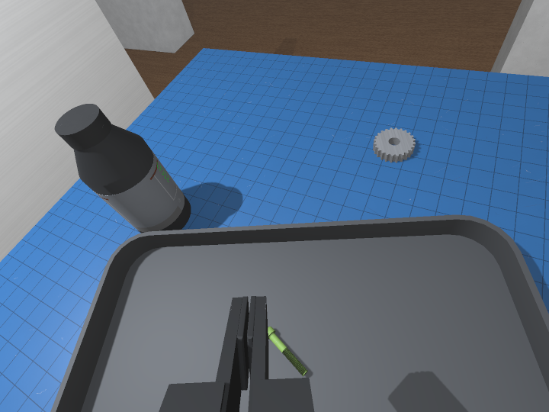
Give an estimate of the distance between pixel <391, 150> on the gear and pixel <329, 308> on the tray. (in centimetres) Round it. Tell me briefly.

Estimated: 15 centimeters.

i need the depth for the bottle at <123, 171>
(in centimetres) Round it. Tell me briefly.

About 21 centimeters.

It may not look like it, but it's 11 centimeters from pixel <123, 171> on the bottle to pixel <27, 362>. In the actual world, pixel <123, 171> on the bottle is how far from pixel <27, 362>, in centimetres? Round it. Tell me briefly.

11 centimeters

